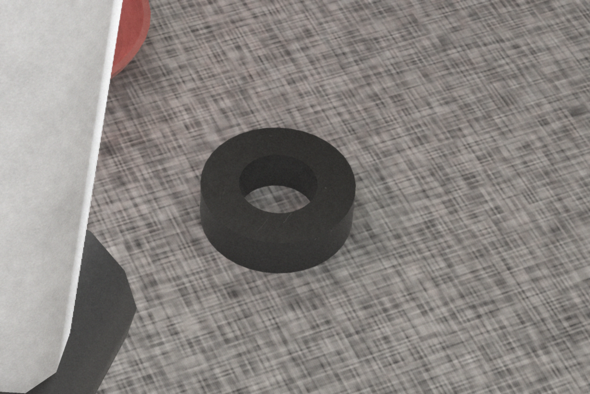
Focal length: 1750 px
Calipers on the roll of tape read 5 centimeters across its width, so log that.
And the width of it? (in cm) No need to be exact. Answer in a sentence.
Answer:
That's given as 5 centimeters.
